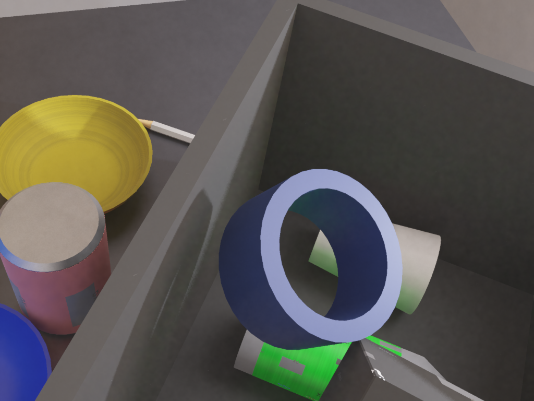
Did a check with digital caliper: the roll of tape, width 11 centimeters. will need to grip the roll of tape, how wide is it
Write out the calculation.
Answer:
Real size = 11.0 cm (given)
No estimate is needed, so the answer is 11.0 cm.
